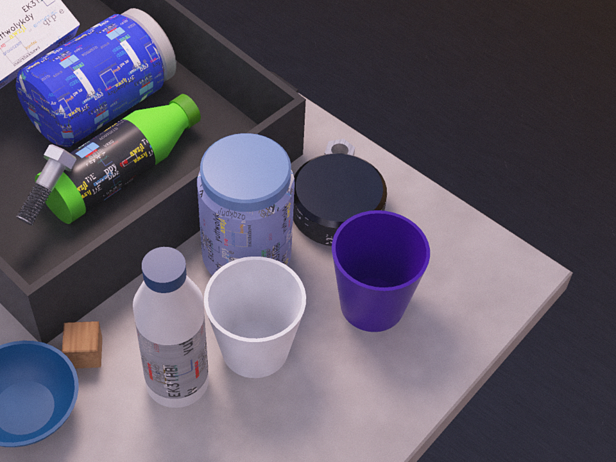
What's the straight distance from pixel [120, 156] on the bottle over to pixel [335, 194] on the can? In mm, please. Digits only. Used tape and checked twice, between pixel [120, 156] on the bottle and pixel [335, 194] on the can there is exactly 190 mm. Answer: 190
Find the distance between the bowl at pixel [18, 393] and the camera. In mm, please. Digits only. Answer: 870
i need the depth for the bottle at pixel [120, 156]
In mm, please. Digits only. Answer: 961
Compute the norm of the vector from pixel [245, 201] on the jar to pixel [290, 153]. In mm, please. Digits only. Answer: 178
